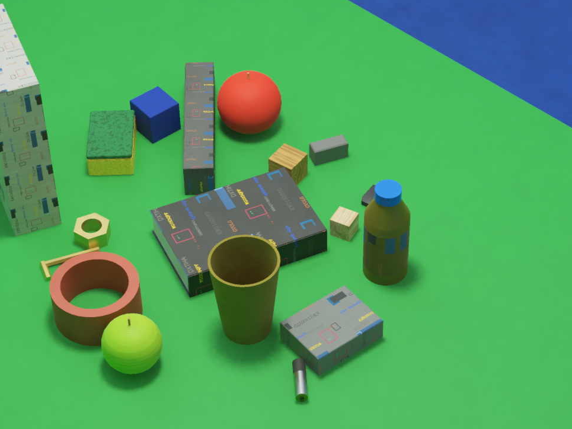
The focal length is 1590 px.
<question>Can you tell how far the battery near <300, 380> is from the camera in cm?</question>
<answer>Roughly 170 cm</answer>
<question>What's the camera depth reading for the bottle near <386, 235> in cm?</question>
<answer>Roughly 177 cm</answer>
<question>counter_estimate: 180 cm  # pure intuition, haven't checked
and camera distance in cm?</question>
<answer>Roughly 177 cm</answer>
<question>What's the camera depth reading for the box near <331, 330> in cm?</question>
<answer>Roughly 174 cm</answer>
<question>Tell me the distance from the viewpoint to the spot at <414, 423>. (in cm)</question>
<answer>Roughly 168 cm</answer>
